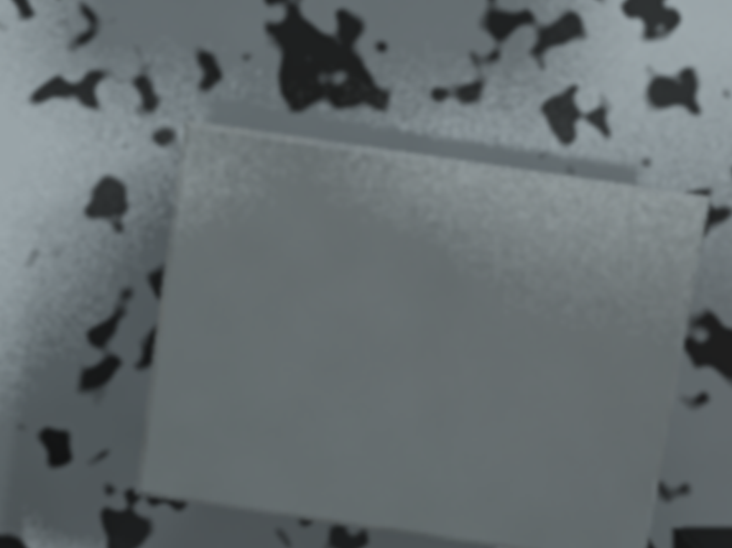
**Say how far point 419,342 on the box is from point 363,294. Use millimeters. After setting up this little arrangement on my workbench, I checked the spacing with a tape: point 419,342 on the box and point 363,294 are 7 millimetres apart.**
7

